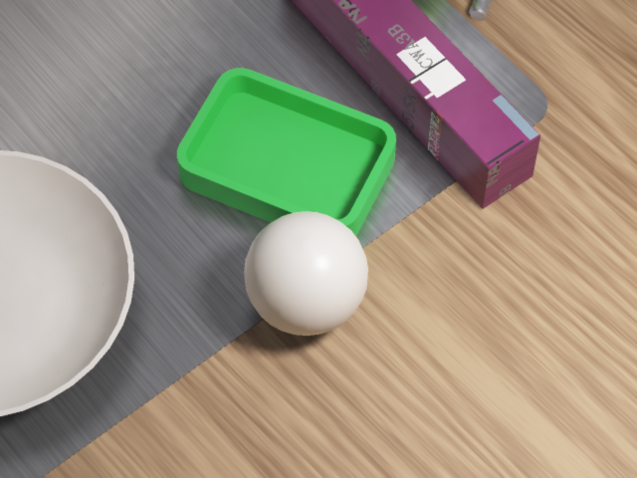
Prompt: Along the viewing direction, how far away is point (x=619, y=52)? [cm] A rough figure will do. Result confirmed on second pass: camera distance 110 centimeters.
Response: 110 centimeters

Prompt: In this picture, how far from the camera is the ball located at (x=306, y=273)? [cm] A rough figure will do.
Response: roughly 95 centimeters

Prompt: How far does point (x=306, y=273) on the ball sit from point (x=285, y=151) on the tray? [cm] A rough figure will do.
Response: roughly 13 centimeters

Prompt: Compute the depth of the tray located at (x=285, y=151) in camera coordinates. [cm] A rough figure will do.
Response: roughly 106 centimeters

